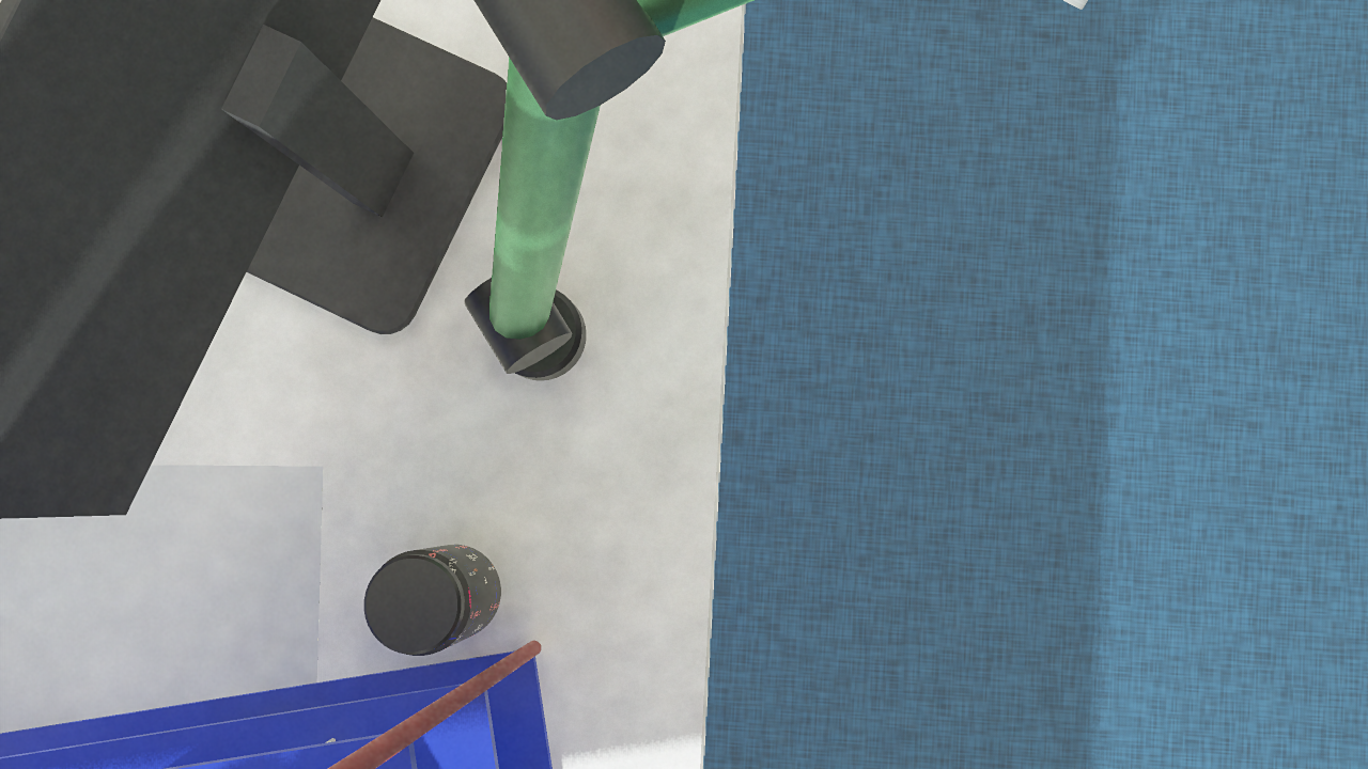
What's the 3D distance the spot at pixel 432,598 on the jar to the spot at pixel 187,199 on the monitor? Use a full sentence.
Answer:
The straight-line distance between the spot at pixel 432,598 on the jar and the spot at pixel 187,199 on the monitor is 297 millimetres.
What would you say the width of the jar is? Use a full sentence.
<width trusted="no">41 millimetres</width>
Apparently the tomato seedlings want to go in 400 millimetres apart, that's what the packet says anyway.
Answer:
For the jar, the width is 68 millimetres.
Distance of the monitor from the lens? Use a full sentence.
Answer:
Relative to the camera, the monitor sits at a depth of 844 millimetres.
